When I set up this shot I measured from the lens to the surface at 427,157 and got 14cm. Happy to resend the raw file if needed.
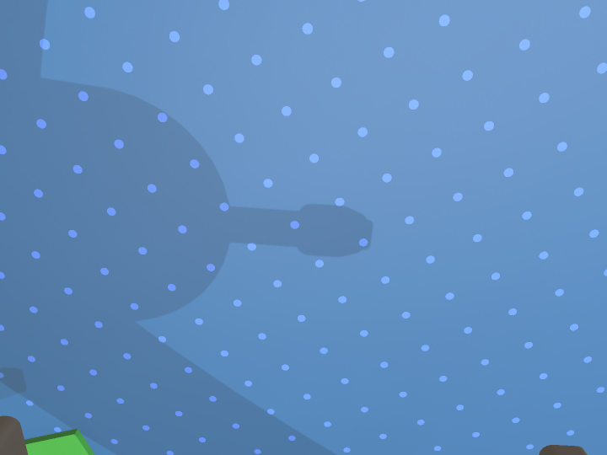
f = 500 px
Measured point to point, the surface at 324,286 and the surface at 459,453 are 9cm apart.
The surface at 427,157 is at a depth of 14cm.
